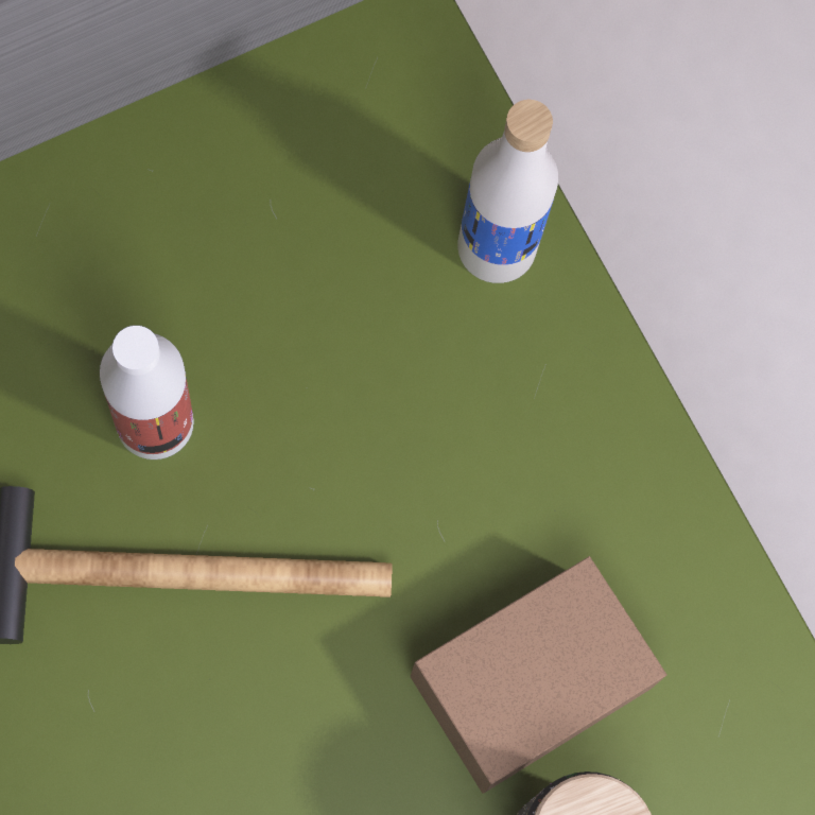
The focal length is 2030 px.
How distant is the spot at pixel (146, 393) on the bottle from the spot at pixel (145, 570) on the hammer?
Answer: About 0.5 feet.
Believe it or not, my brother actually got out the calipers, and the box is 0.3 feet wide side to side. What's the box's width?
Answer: 0.3 feet.
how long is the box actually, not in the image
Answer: About 0.5 feet.
